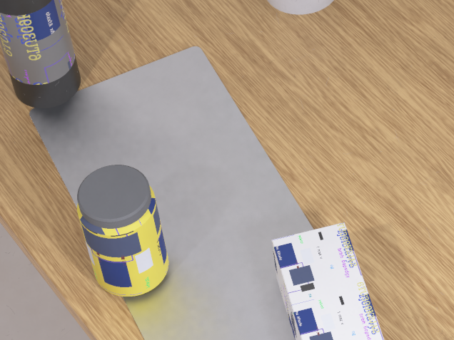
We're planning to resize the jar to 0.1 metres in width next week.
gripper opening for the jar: 0.08 metres.
